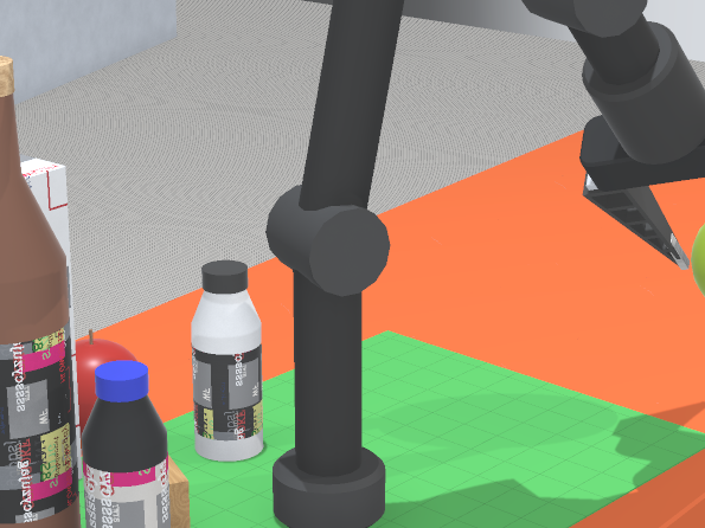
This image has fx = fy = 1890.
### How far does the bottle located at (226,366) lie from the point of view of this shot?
1224 mm

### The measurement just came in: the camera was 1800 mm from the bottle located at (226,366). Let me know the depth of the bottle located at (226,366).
1800 mm

